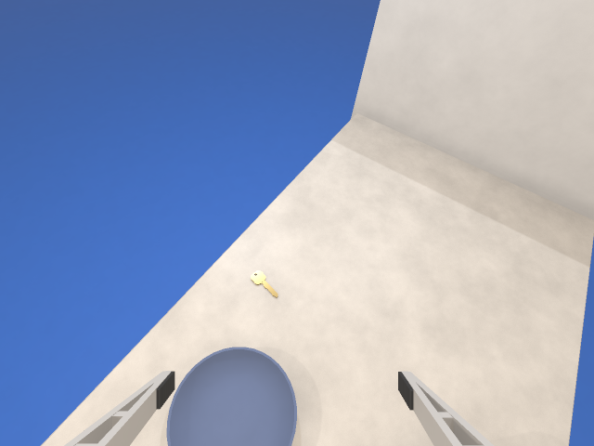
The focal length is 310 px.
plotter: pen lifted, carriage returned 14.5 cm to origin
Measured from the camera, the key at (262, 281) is 46.2 cm away.
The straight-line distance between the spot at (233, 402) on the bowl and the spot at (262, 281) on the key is 16 cm.
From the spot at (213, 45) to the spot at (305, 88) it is 81.5 cm.
